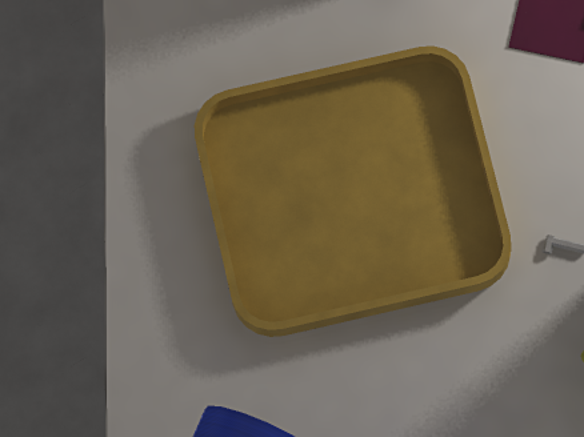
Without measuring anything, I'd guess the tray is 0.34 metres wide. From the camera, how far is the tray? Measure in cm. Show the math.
Actual size ≈ 27.1 cm
Edge pixels: (213, 222), (490, 158)
Size in the image = √((490 - 213)² + (222 - 158)²) = 284 px
Focal length ≈ 3250 px
Depth = focal length · actual size / size in the image = 3250 · 27.1 / 284 = 310.1 cm
